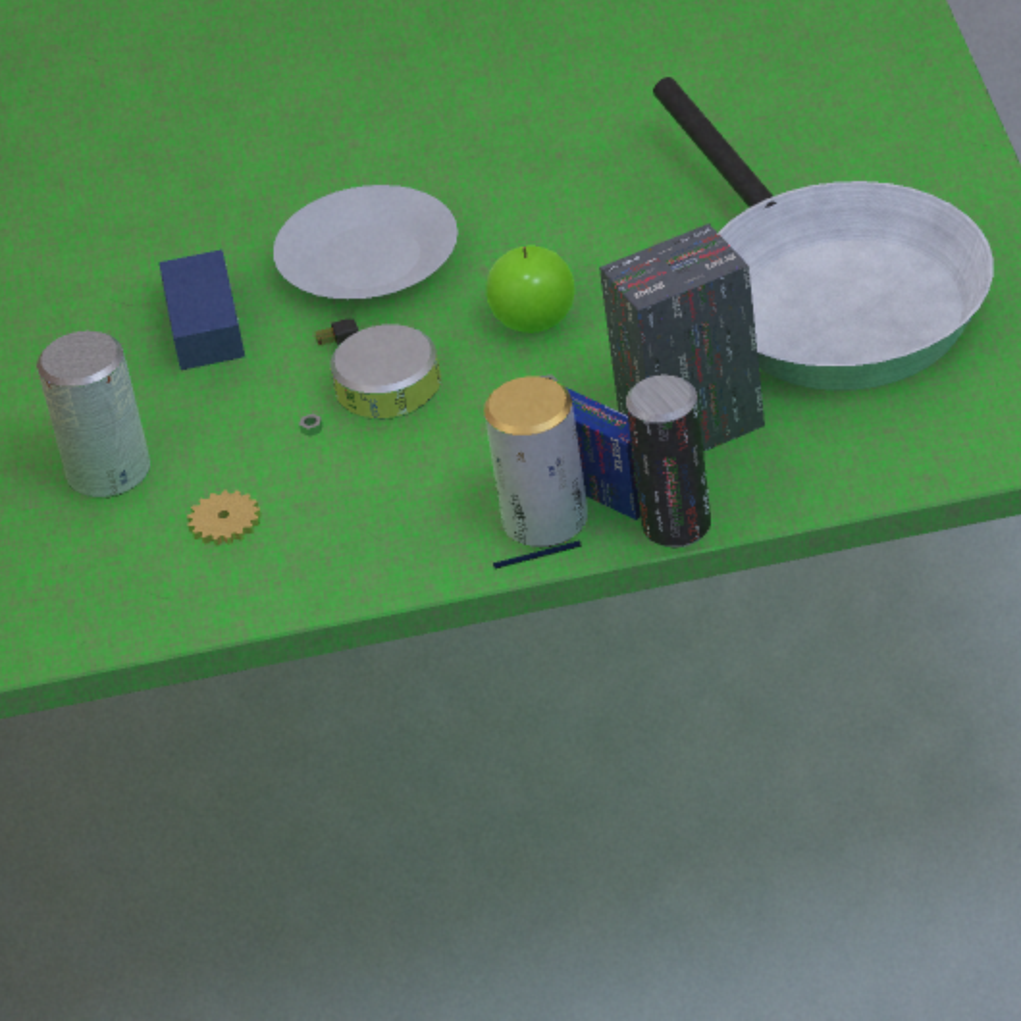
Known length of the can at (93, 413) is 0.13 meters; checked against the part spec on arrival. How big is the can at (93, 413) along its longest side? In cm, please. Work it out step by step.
True size ≈ 13.0 cm (given)
No estimate is needed, so the answer is 13.0 cm.
